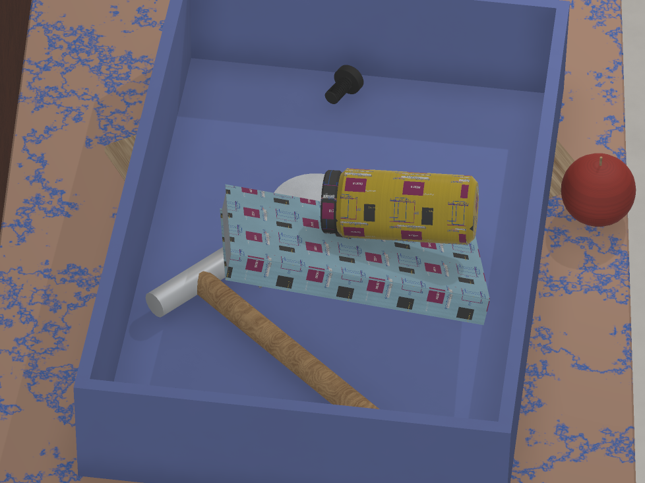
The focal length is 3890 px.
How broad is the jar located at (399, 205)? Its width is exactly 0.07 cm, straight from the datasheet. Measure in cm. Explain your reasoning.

0.07 cm can't be right, so I'll go by the picture.
Depth ≈ 369.8 cm
Opposite edges: (397, 240), (401, 171)
Size in pixels = sqrt((401 - 397)^2 + (240 - 171)^2) = 69 px
True size = depth * size in pixels / focal length = 369.8 * 69 / 3890 = 6.6 cm
